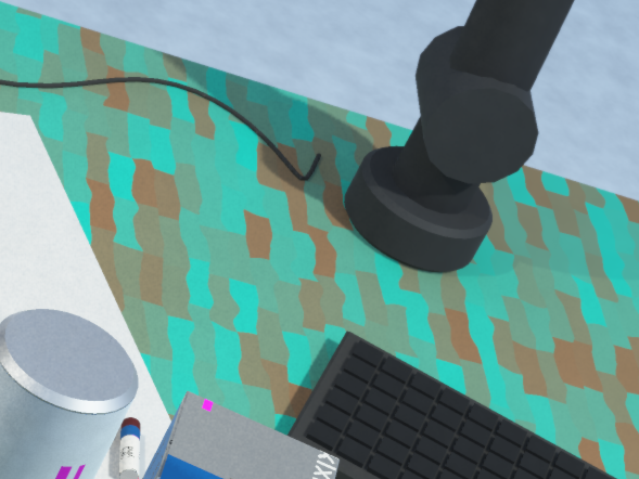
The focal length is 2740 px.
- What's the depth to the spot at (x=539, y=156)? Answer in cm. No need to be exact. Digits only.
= 389
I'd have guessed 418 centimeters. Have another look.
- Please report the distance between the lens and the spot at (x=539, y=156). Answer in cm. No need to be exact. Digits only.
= 389
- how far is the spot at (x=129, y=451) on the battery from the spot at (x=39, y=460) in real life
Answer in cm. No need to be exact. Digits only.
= 14
